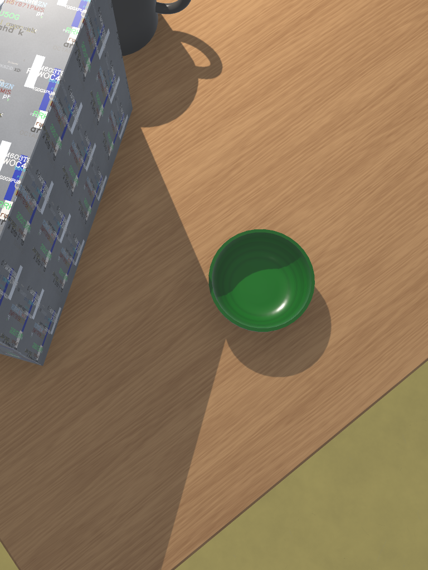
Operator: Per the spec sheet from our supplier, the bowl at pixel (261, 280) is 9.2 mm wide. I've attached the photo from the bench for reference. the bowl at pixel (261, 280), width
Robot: Roughly 9.2 centimetres. The 9.2 mm figure must have the wrong number or unit.
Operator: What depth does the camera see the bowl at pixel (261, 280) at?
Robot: 60.4 centimetres or so.
